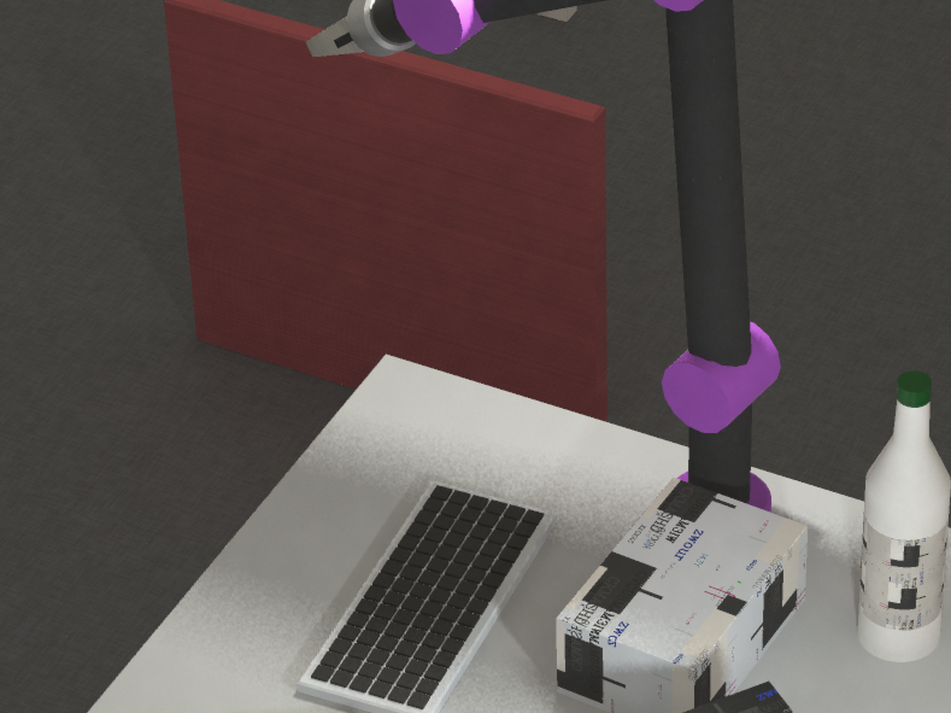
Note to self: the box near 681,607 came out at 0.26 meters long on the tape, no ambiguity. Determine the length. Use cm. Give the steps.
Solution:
Actual span = 26.0 cm (your figure)
No estimate is needed, so the answer is 26.0 cm.
